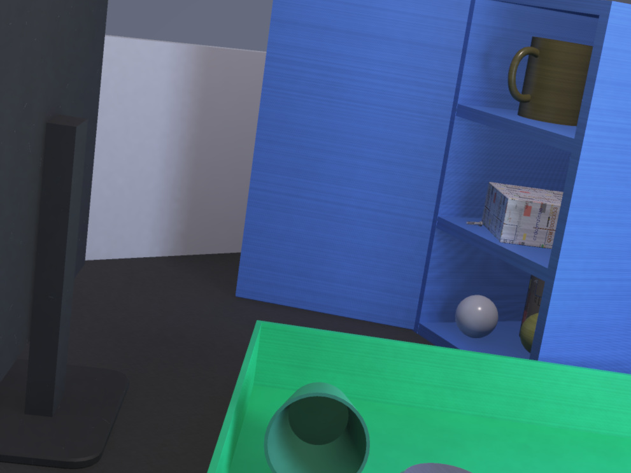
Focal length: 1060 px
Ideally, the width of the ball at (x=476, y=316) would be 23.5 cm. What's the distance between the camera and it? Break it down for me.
Real size ≈ 5.4 cm
Edge pixels: (455, 316), (497, 316)
Size in pixels = 497 − 455 = 42 px
Depth = focal length × real size ÷ size in pixels = 1060 × 5.4 ÷ 42 = 136.3 cm
